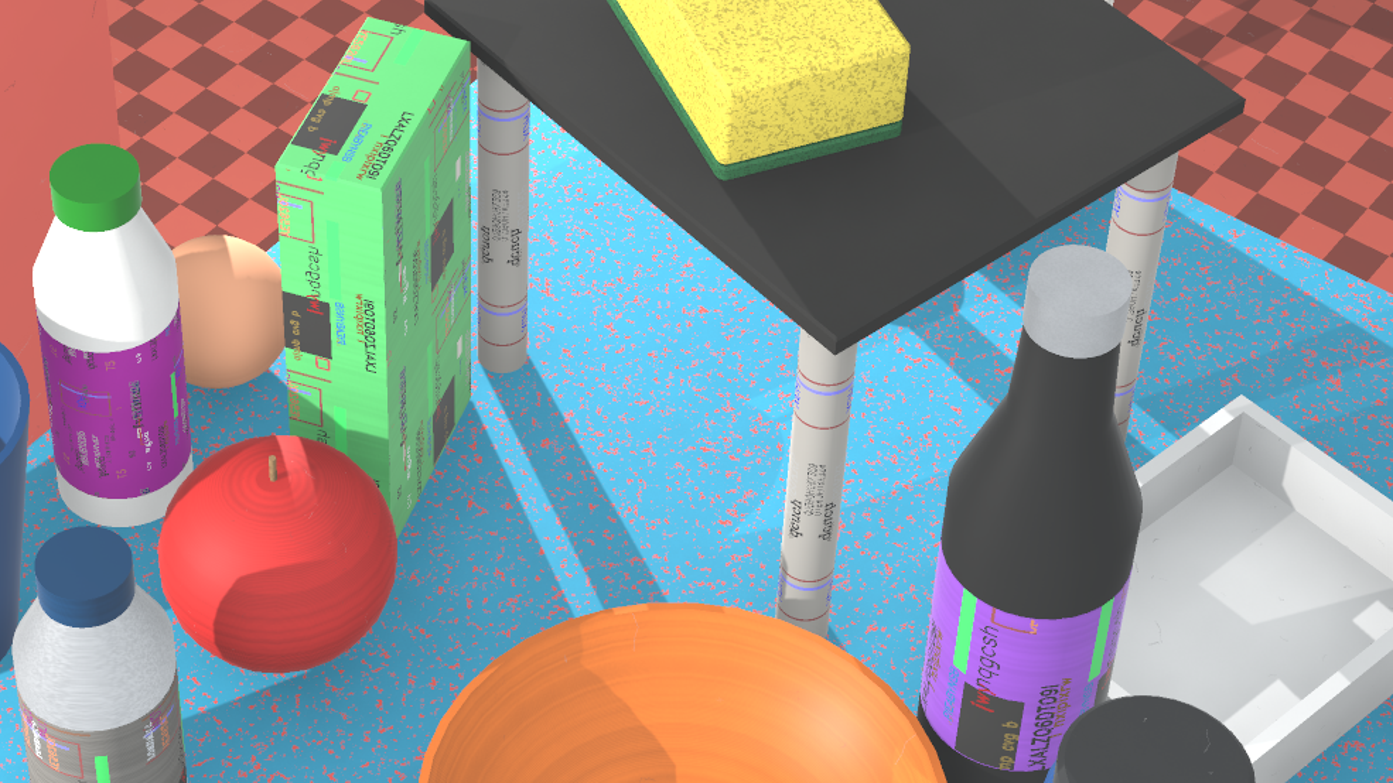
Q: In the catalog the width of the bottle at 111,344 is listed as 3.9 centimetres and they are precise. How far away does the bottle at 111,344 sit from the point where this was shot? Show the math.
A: Actual size ≈ 3.9 cm (as stated)
Endpoints: (40, 341), (182, 328)
Size in the image = √((182 − 40)² + (341 − 328)²) = 143 px
Focal length ≈ 3410 px
Depth = focal length × actual size ÷ size in the image = 3410 × 3.9 ÷ 143 = 93.0 cm
